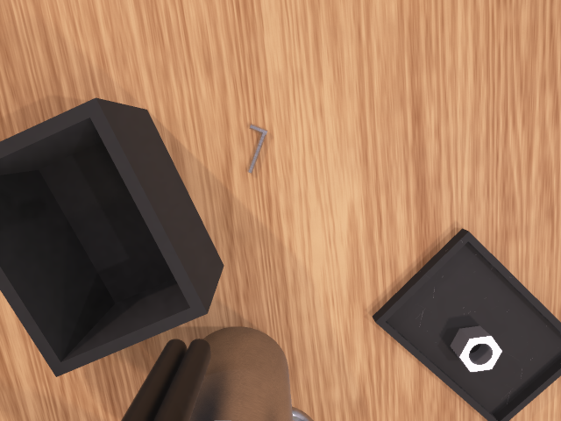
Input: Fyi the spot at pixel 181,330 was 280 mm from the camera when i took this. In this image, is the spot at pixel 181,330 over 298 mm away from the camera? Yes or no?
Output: No.
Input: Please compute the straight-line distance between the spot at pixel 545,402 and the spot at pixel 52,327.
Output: 380 mm.
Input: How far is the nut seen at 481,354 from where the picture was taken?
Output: 283 mm.
